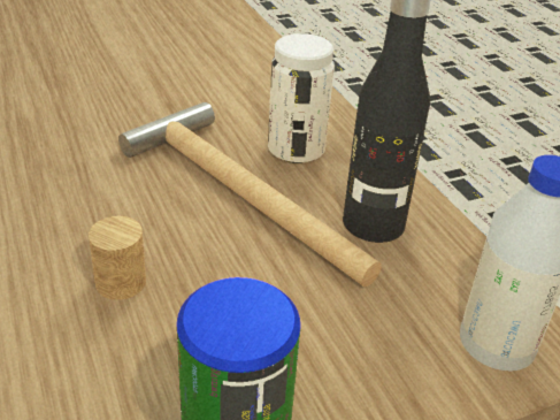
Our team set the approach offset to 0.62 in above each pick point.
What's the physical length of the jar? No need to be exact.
5 in
